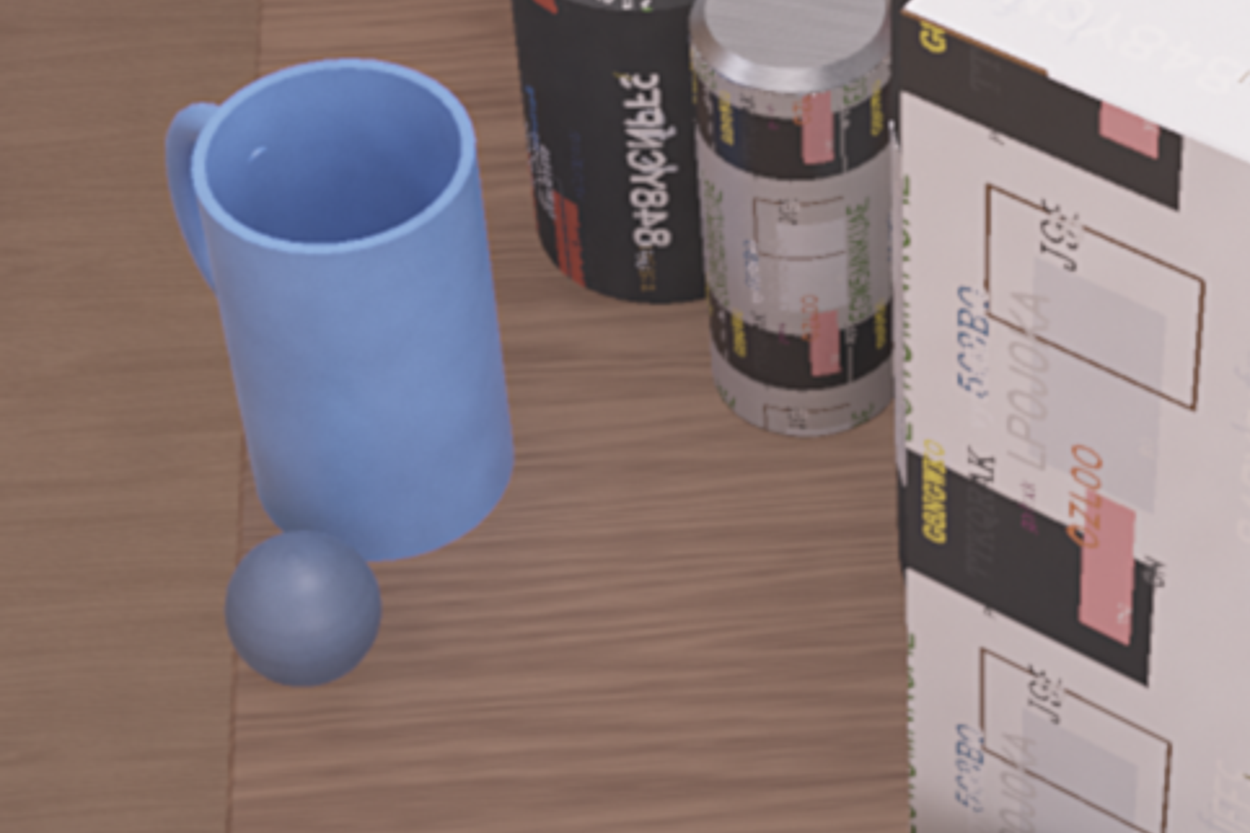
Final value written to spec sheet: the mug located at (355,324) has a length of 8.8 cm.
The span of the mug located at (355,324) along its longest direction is 8.8 cm.
